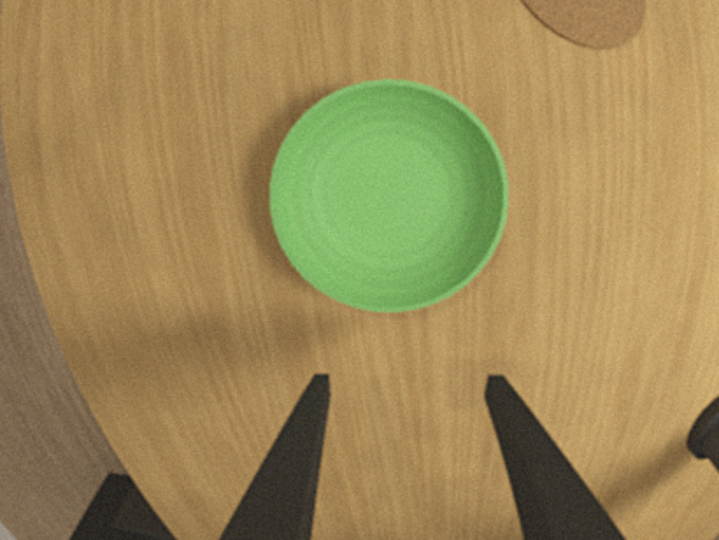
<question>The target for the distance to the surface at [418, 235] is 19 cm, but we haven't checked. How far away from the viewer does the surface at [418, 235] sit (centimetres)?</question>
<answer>22 cm.</answer>
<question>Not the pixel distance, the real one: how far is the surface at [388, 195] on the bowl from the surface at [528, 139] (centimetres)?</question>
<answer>9.1 cm.</answer>
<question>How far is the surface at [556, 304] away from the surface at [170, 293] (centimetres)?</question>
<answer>26.7 cm.</answer>
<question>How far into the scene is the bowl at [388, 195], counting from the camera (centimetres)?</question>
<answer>21.3 cm.</answer>
